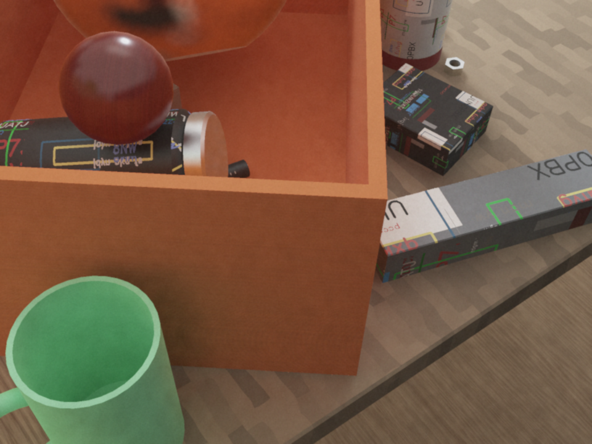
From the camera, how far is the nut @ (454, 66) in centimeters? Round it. Estimated at 64 cm.
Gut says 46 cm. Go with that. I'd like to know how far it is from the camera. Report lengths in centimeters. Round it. Its depth is about 64 cm.
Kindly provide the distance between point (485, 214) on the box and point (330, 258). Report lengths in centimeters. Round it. Close to 18 cm.
